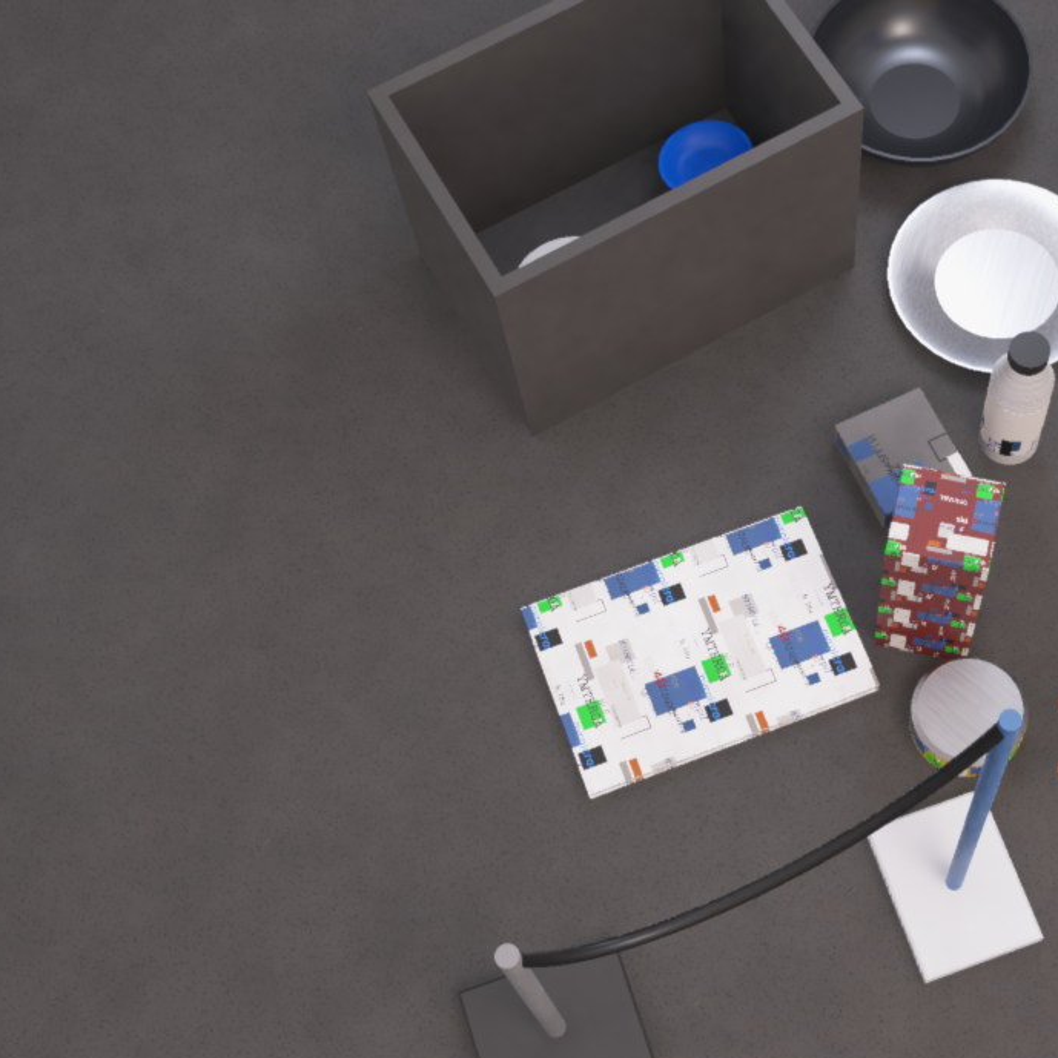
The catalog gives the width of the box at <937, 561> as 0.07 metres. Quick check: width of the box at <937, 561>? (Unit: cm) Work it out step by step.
Real size ≈ 7.0 cm (from the question)
Answer: 7.0 cm
